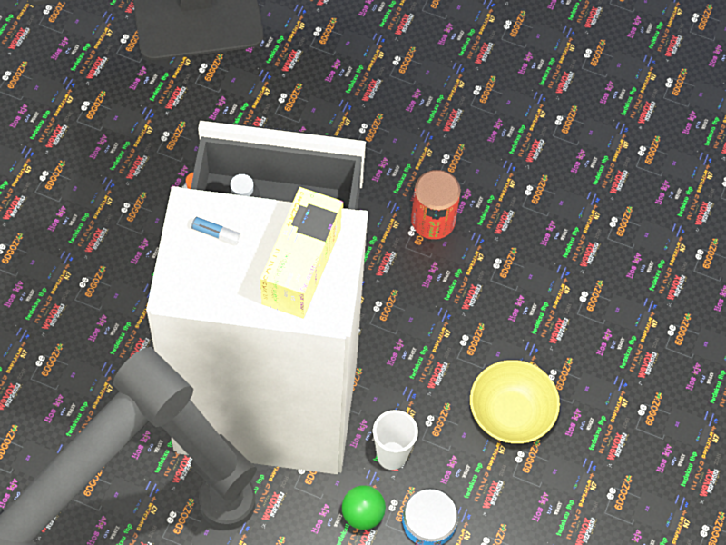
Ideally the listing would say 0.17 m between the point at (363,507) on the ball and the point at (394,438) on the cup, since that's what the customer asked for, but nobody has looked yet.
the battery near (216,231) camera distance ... 2.2 m
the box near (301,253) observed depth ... 2.12 m
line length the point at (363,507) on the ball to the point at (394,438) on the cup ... 0.15 m
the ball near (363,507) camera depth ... 2.52 m
